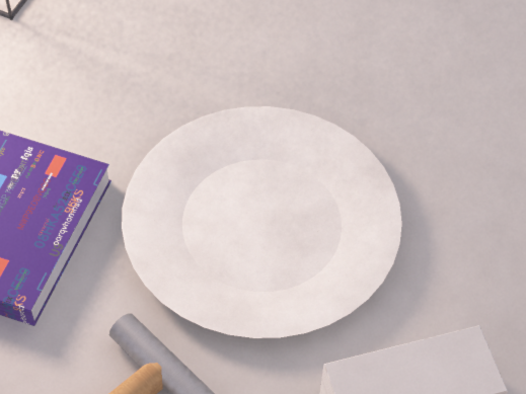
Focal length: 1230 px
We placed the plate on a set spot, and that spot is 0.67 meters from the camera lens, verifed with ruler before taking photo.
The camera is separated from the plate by 0.67 meters.
